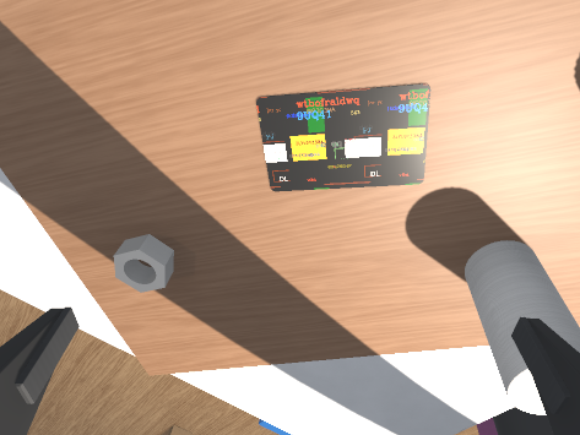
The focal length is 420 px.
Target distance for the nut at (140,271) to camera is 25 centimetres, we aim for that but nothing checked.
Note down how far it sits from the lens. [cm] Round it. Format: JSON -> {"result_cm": 28}
